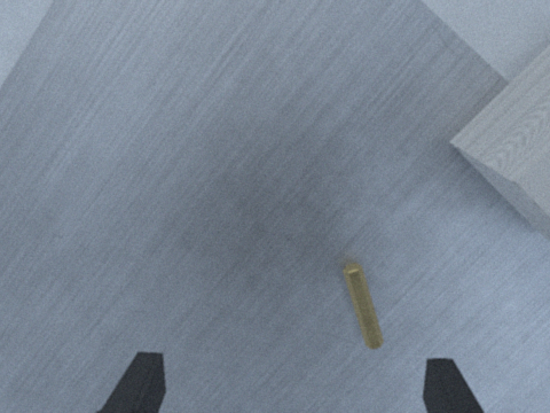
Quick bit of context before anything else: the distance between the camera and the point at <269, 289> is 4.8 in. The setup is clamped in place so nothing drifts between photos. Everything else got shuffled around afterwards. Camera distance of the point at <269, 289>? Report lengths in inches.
4.8 in
